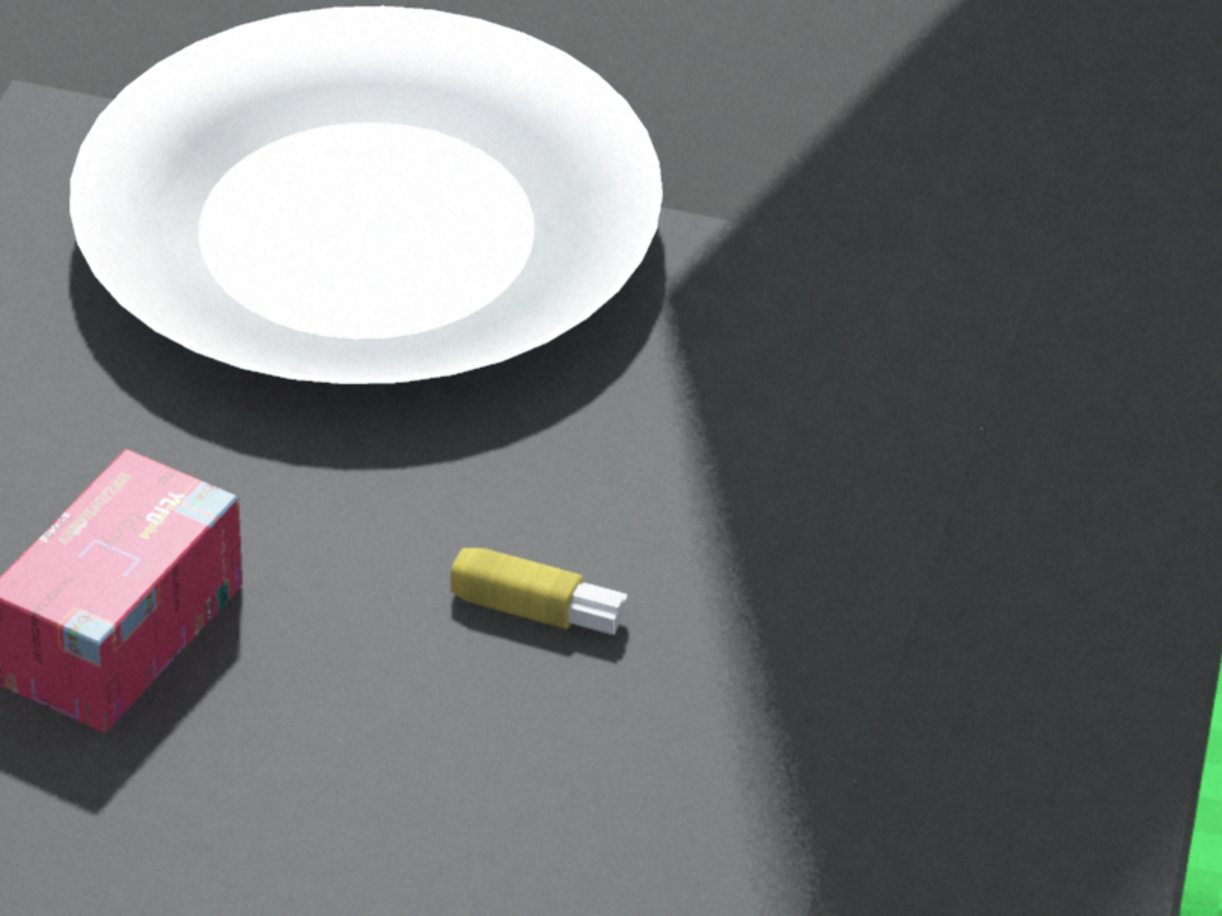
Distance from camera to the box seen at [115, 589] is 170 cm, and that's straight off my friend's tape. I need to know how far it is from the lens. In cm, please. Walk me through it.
Depth = 170.0 cm (from the question)
So the depth is 170.0 cm.
